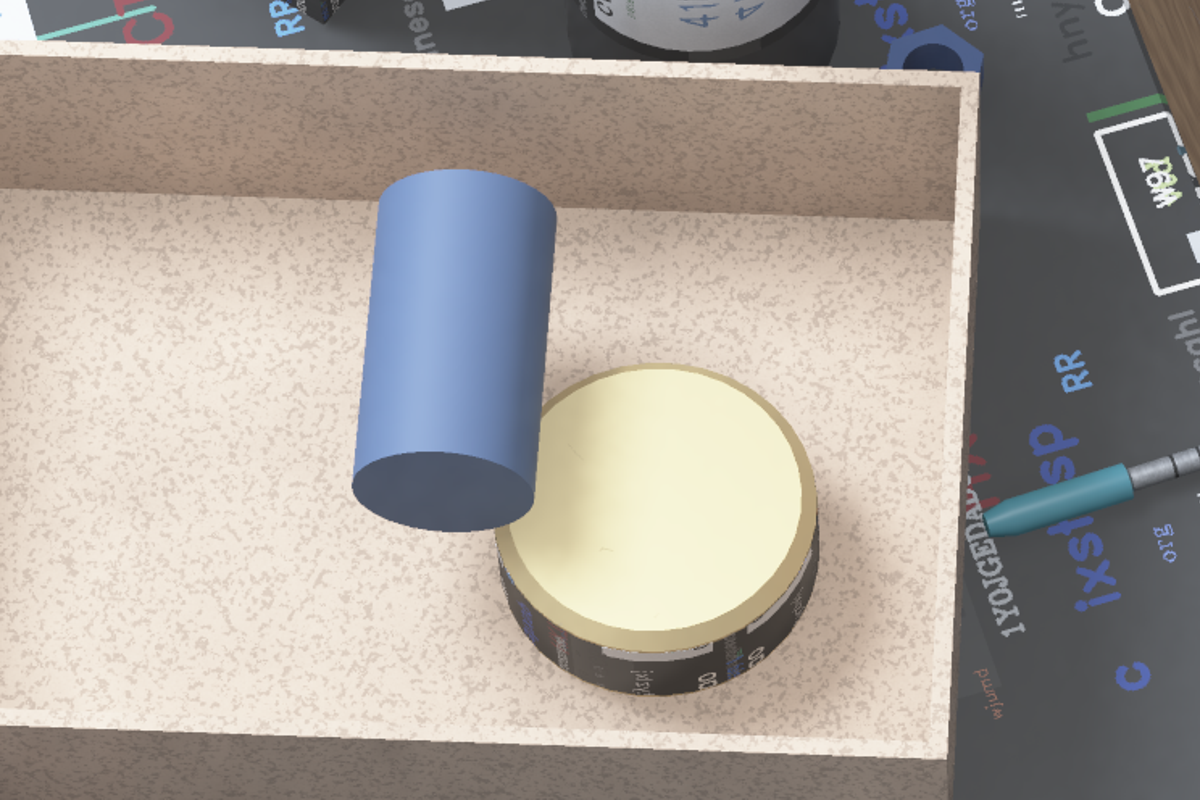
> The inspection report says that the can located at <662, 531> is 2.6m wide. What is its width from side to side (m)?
2.6m can't be right. It looks like about 0.08m.
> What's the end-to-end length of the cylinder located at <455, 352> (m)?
Approx. 0.09m
